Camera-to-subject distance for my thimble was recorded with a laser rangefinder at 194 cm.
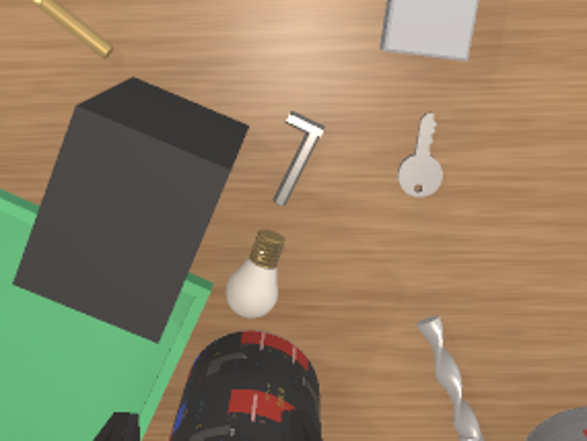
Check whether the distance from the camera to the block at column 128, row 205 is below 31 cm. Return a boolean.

True

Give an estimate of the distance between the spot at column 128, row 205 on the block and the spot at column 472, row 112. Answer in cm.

16

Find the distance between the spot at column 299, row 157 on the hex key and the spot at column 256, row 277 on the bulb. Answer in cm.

6

